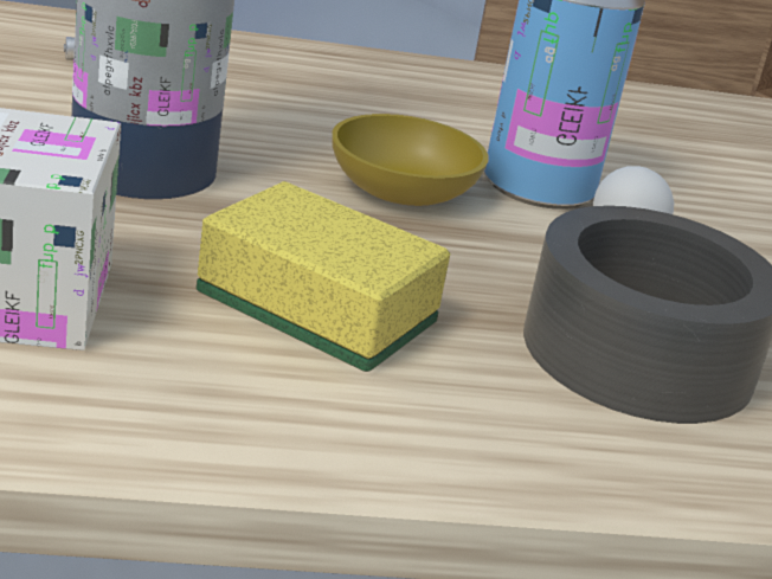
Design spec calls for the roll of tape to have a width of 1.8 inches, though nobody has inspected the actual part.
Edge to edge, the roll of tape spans 3.9 inches.
